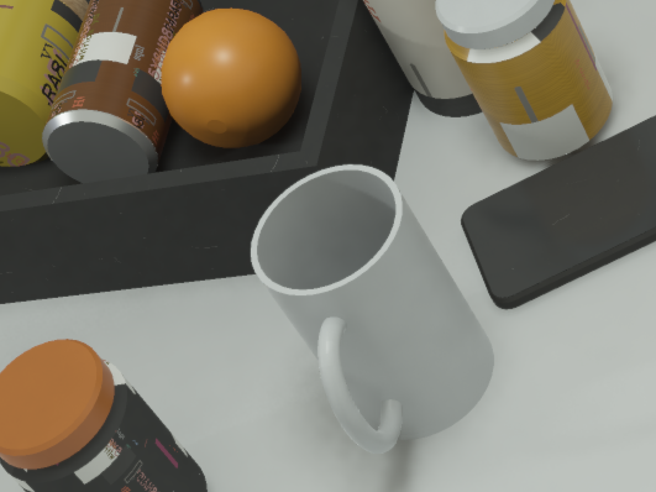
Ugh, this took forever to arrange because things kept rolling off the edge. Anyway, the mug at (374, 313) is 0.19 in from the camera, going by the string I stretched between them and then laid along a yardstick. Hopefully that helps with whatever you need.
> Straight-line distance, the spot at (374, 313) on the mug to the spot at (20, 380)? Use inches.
approximately 6.6 in
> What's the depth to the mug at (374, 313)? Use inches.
Roughly 33.3 in. The 0.19 in figure must have the wrong number or unit.
